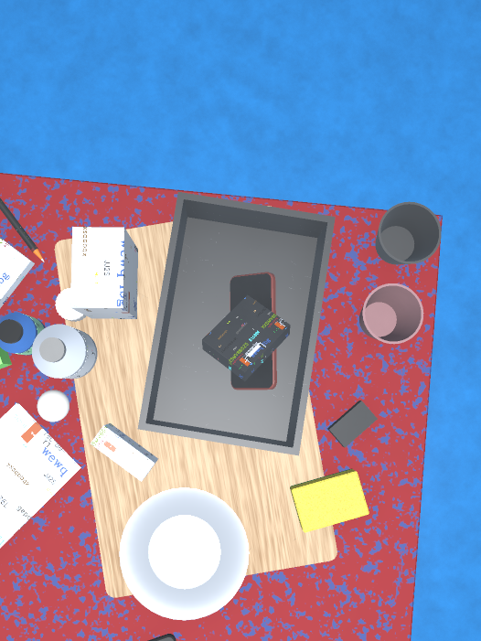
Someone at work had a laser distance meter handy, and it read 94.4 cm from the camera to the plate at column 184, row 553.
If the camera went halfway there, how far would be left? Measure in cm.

47.2 cm

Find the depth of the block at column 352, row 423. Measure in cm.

94.3 cm

